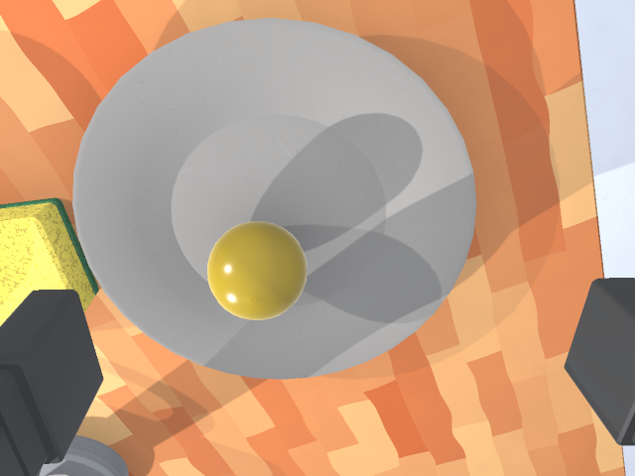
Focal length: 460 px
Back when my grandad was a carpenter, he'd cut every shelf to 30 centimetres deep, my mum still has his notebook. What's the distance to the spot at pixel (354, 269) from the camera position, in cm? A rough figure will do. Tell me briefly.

30 centimetres.

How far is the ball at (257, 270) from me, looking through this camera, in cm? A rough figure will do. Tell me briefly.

24 centimetres.

